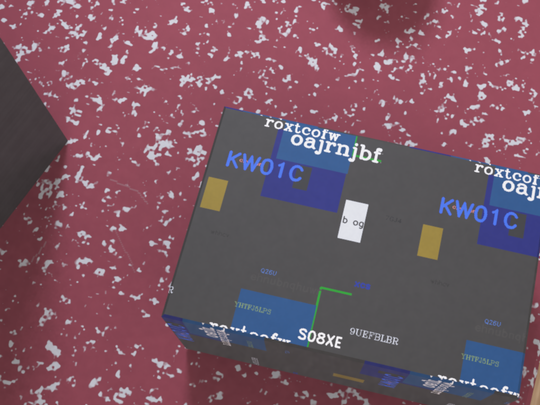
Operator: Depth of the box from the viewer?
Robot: about 22.5 cm
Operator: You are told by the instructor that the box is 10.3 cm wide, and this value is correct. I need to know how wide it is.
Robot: 10.3 cm
